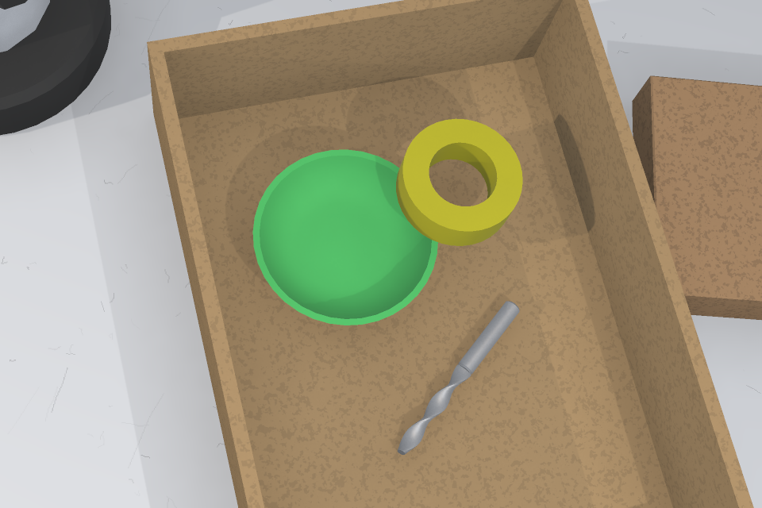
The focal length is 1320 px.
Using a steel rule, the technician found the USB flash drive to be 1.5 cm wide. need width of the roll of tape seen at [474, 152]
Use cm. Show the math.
Distance from the camera ≈ 60.5 cm
Edges: (405, 155), (512, 209)
Apparent span = sqrt((512 - 405)^2 + (209 - 155)^2) = 120 px
True span = distance from the camera * apparent span / focal length = 60.5 * 120 / 1320 = 5.5 cm
